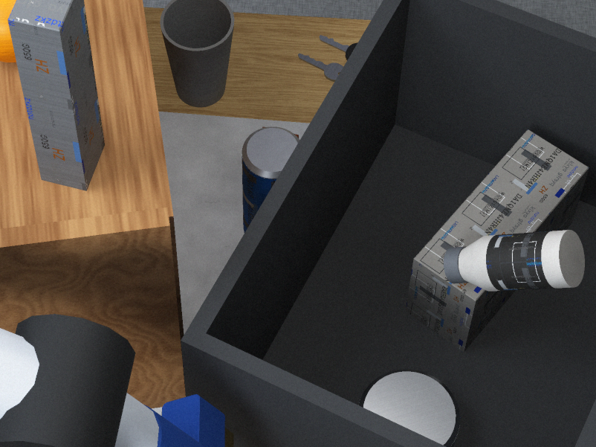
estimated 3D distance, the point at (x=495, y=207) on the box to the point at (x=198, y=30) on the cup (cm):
35
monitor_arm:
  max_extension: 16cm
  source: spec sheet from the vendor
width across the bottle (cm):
4
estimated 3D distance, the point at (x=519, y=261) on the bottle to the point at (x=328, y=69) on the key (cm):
37
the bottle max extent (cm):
11
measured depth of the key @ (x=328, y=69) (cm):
161
